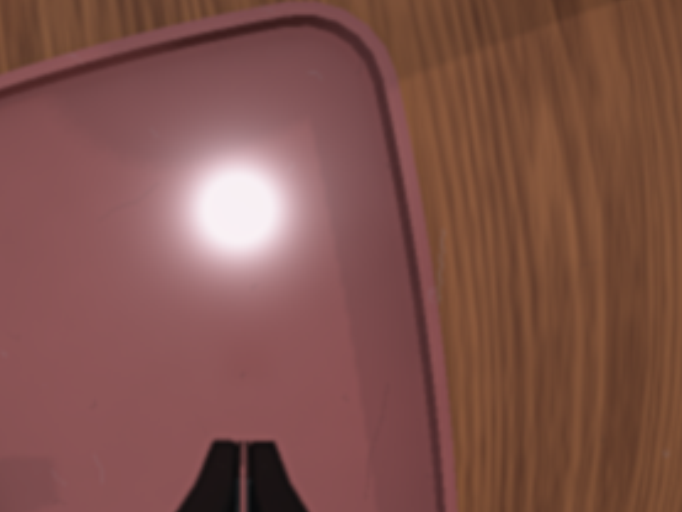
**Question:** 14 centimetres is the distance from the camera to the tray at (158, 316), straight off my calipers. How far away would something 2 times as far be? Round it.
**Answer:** 28 centimetres

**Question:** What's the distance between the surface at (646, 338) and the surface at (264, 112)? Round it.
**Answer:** 12 centimetres

